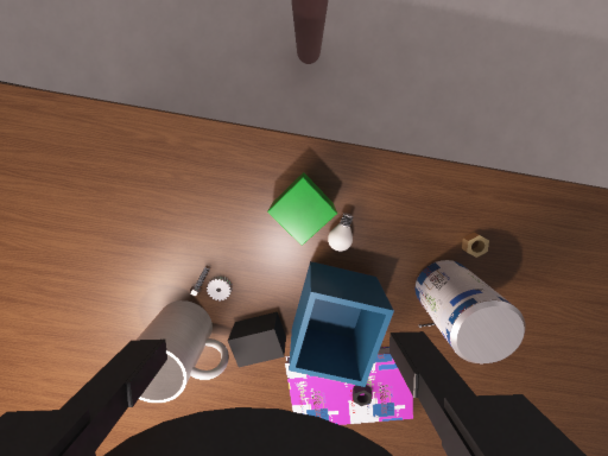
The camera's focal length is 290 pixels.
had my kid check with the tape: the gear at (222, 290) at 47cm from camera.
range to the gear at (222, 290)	47cm
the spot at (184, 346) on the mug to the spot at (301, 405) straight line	25cm
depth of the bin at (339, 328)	50cm
